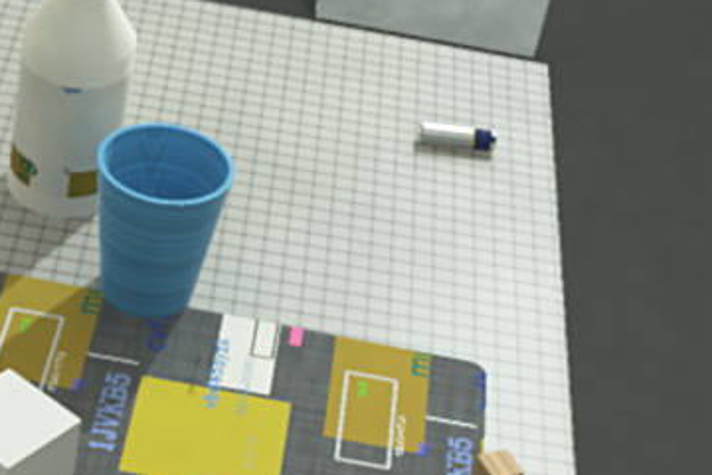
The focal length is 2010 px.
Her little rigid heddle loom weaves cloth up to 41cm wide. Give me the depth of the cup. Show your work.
True size: about 6.4 cm
Endpoints: (99, 220), (218, 220)
Size in pixels = 218 - 99 = 119 px
Distance from the camera = focal length * true size / size in pixels = 2010 * 6.4 / 119 = 108.1 cm
